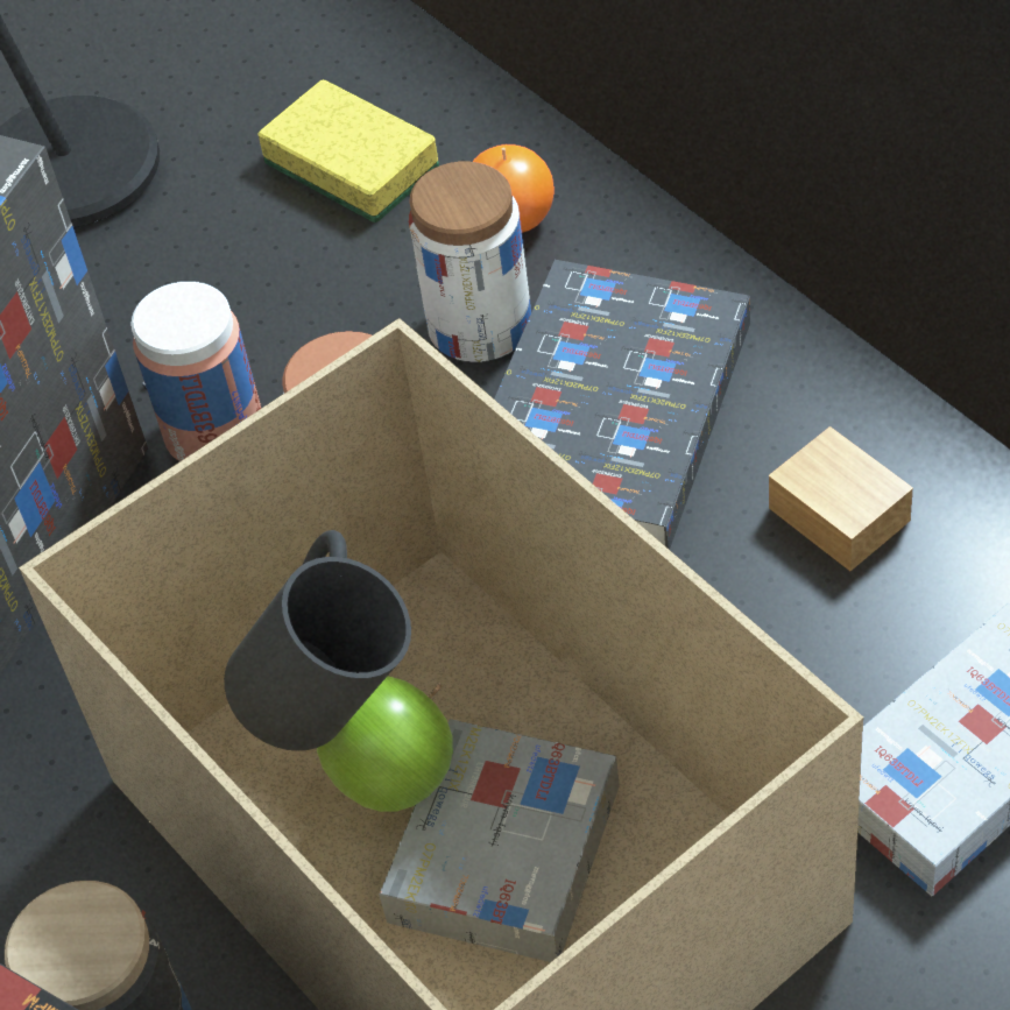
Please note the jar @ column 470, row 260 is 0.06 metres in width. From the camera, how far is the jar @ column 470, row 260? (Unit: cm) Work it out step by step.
True size ~ 6.0 cm (your figure)
Opposite edges: (418, 268), (523, 254)
Size in pixels = sqrt((523 - 418)**2 + (268 - 254)**2) = 106 px
Focal length ~ 2320 px
Depth = focal length * true size / size in pixels = 2320 * 6.0 / 106 = 131.3 cm
